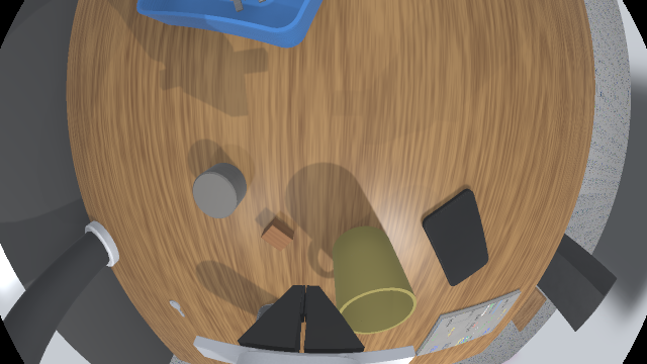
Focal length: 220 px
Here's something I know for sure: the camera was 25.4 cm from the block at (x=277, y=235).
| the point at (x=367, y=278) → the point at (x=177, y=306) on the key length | 43.1 cm. |
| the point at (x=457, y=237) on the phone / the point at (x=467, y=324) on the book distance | 32.5 cm. |
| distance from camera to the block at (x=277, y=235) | 25.4 cm. |
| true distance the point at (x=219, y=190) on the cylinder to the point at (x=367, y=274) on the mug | 17.3 cm. |
